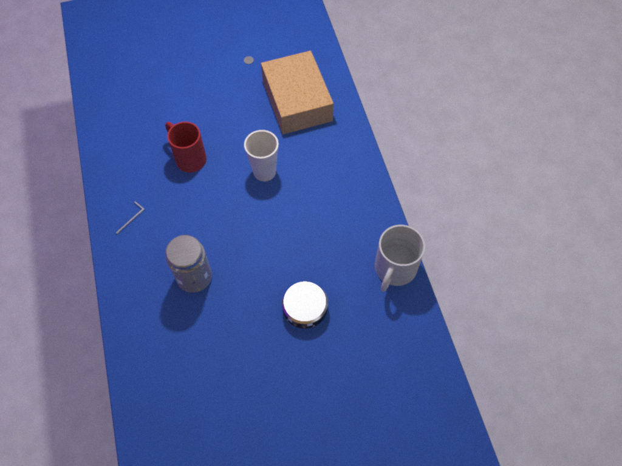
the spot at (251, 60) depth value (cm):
148.8
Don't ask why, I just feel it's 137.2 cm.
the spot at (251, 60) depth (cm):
148.8
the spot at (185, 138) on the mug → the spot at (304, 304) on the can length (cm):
44.7
